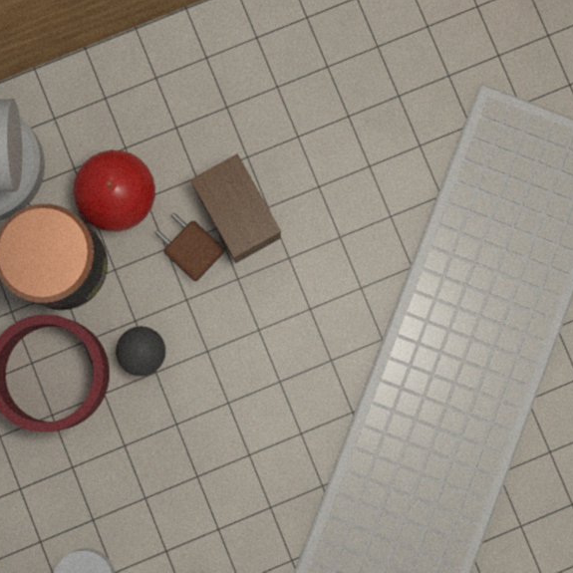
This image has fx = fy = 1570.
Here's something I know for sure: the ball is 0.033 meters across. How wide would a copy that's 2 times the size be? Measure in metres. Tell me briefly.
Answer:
It works out to 0.066 m.
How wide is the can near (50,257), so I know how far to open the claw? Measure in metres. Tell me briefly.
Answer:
0.062 m wide.
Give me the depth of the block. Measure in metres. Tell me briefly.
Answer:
The camera is 1.064 m from the block.
